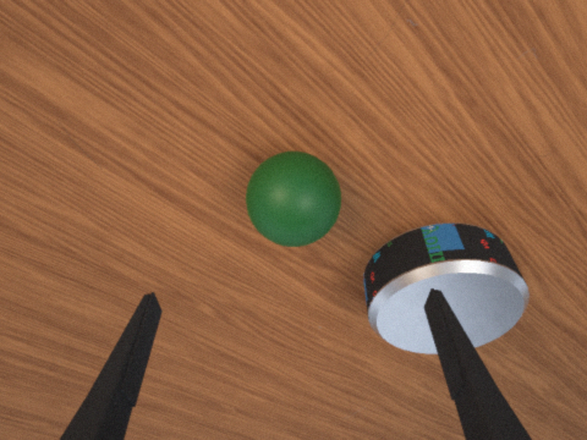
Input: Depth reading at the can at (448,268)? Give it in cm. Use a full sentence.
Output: Measured from the camera, the can at (448,268) is 18.1cm away.
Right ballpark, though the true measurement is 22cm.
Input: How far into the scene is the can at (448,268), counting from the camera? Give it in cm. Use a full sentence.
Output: The range from the camera to the can at (448,268) is 22cm.
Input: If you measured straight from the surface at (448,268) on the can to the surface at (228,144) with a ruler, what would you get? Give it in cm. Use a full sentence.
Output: The segment joining the surface at (448,268) on the can and the surface at (228,144) has a length of 14.6cm.
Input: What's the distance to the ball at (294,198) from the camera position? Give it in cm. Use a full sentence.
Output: The distance from the camera to the ball at (294,198) is 18.2cm.
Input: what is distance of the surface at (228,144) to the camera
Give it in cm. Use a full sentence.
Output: The range from the camera to the surface at (228,144) is 21.7cm.
